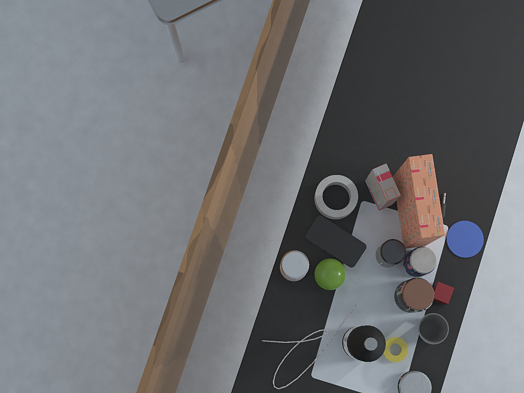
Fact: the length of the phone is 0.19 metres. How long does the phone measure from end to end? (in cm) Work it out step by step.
True span = 19.0 cm (from the question)
There's nothing to calculate: the length is 19.0 cm.
